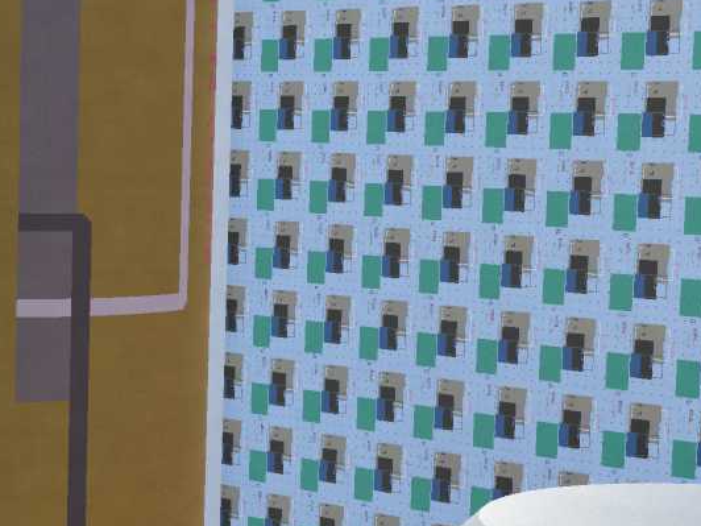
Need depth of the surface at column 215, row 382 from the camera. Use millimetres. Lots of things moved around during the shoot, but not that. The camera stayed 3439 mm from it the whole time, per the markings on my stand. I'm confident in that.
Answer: 3439
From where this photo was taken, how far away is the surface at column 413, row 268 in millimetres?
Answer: 3198
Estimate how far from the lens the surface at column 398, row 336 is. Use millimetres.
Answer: 3219
